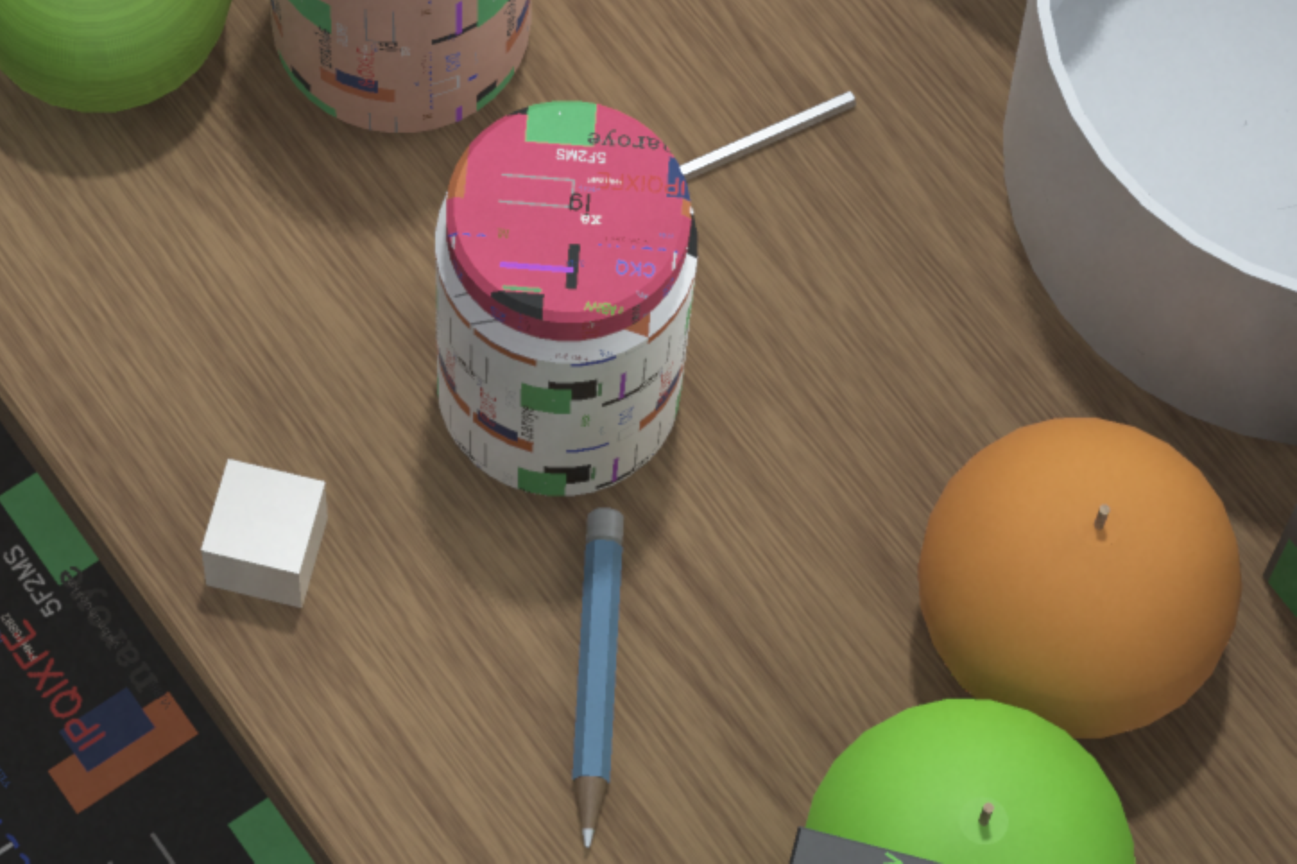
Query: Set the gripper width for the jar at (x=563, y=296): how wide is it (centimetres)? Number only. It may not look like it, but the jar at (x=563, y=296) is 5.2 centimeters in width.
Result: 5.2
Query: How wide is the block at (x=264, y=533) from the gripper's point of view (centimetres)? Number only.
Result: 2.4
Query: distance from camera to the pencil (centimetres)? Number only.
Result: 92.2
